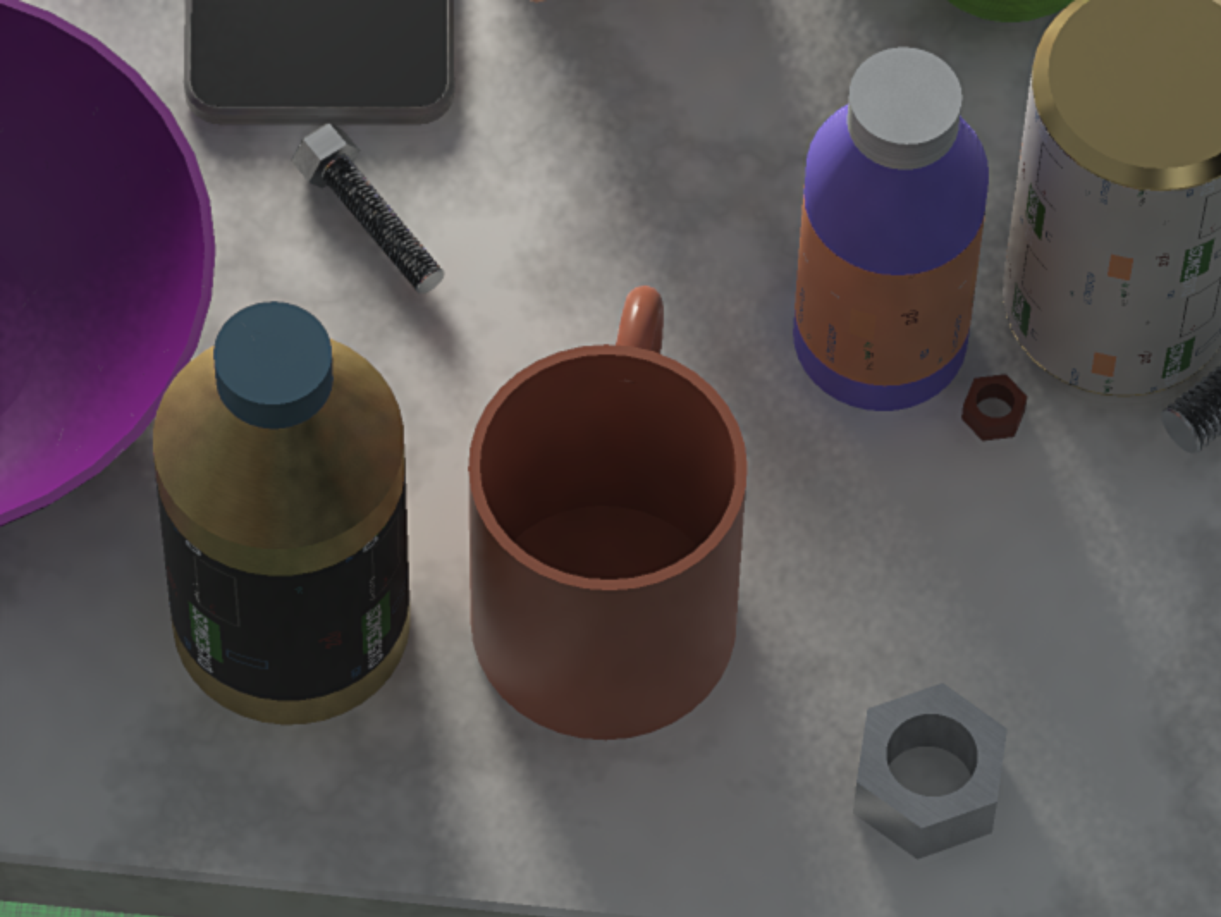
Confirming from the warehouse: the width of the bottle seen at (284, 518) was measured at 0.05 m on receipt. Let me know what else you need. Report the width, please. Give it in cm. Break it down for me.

True span = 5.0 cm, as given
No estimate is needed, so the answer is 5.0 cm.
